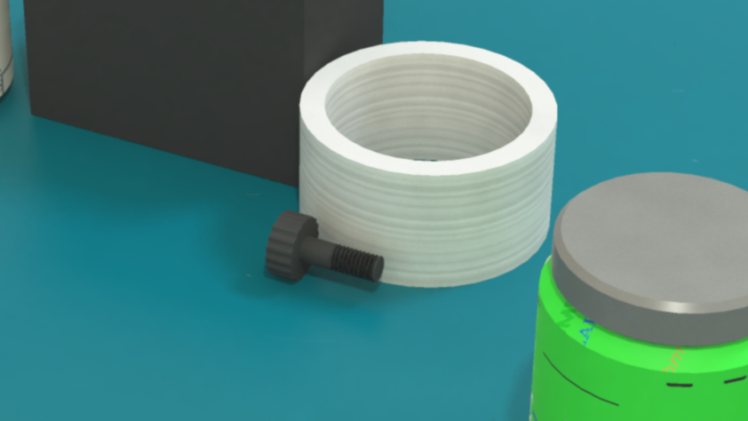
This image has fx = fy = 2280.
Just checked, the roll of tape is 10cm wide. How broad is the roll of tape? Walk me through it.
Actual size ≈ 10.0 cm (as stated)
Answer: 10.0 cm
